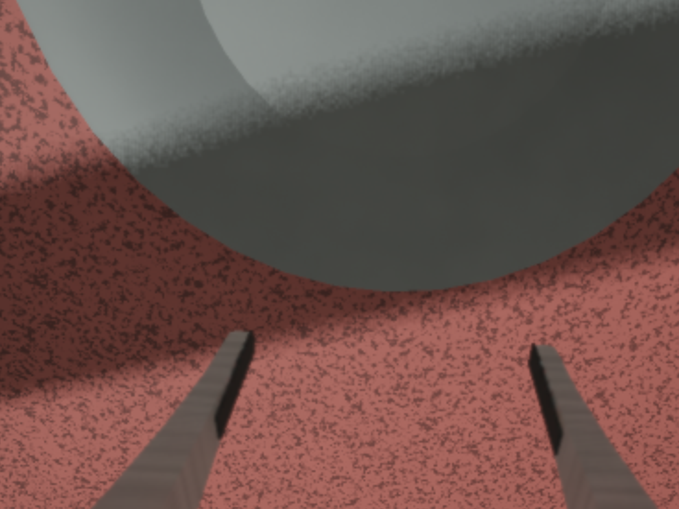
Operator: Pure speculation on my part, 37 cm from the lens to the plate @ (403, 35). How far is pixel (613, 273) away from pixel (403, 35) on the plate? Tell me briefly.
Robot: About 11.2 cm apart.
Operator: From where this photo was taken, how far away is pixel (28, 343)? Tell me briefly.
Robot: 23.2 cm from the camera.
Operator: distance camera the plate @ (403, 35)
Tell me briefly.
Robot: 16.5 cm, roughly.
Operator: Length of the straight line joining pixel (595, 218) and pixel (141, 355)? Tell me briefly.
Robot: Somewhere around 17.7 cm.
